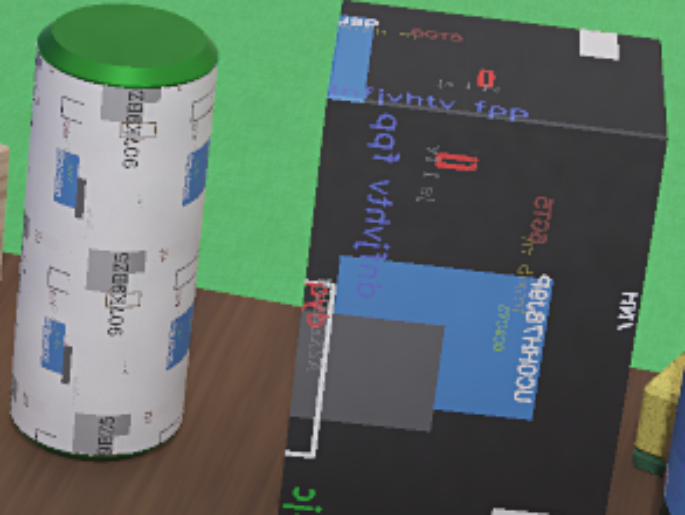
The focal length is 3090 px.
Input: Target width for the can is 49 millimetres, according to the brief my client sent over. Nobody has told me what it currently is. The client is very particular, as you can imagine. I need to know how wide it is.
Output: I'd estimate 52 millimetres.
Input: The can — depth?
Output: Estimated at 911 millimetres.
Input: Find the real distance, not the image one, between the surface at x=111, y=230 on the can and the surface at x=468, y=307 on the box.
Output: I'd say 118 millimetres.
